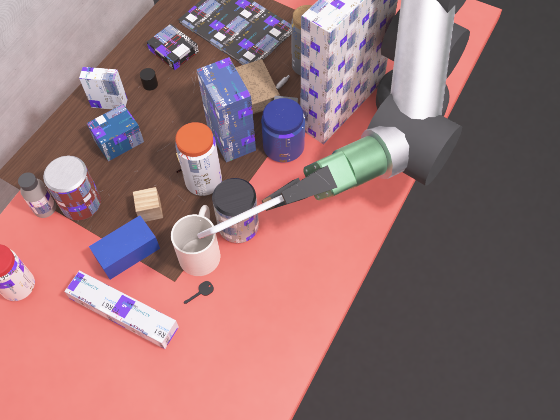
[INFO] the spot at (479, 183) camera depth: 241 cm.
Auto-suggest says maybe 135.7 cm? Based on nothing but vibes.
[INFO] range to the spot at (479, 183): 241 cm.
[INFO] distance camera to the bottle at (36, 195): 123.6 cm.
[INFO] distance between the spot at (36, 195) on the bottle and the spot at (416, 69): 67.7 cm.
